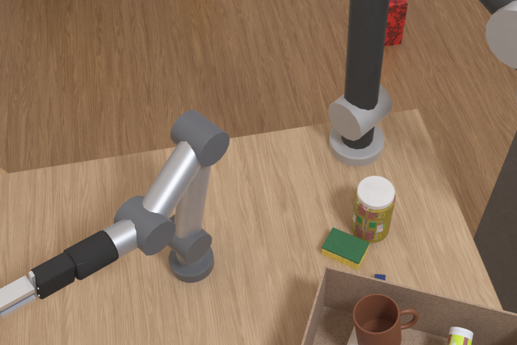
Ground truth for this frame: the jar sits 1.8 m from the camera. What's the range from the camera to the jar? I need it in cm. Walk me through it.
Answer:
Depth = 180.0 cm (your figure)
Answer: 180.0 cm
